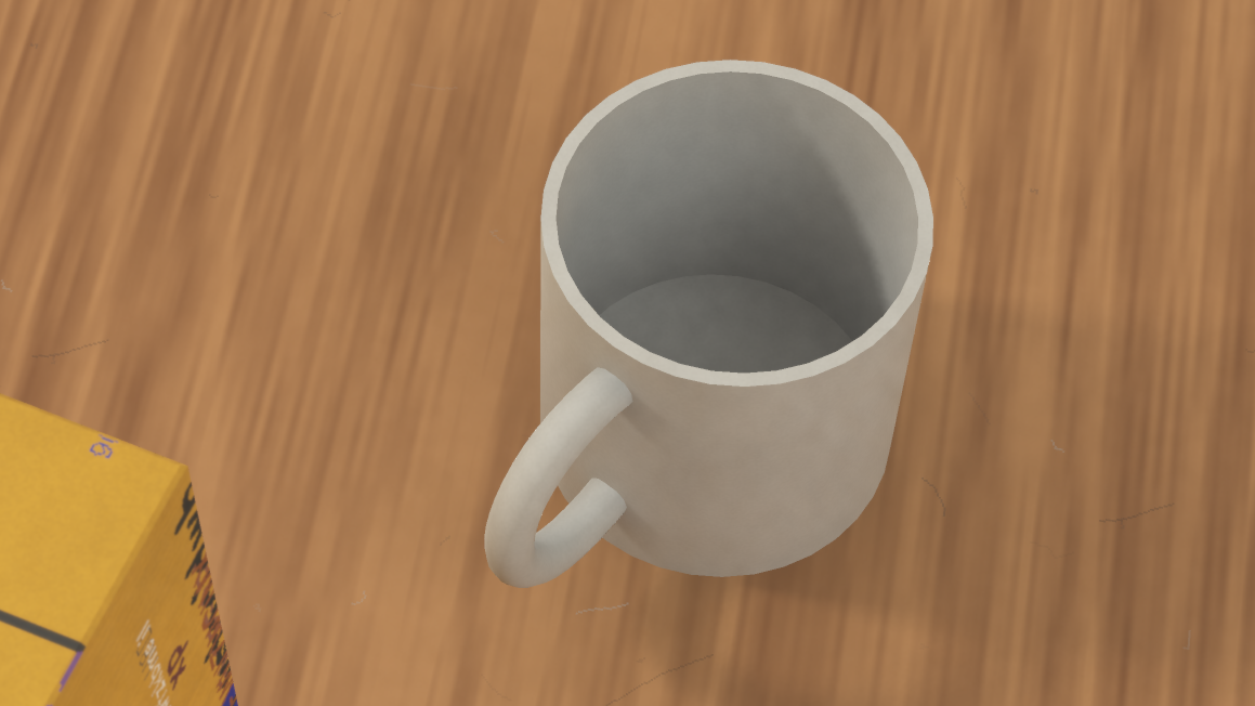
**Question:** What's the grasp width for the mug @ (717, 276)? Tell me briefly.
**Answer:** Around 7.5 cm, I'd say.

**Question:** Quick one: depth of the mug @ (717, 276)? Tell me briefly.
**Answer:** Depth: 66.8 cm.

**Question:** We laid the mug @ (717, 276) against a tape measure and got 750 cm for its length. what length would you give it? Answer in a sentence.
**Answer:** About 11 cm, going by the photo. Is 750 cm a typo?

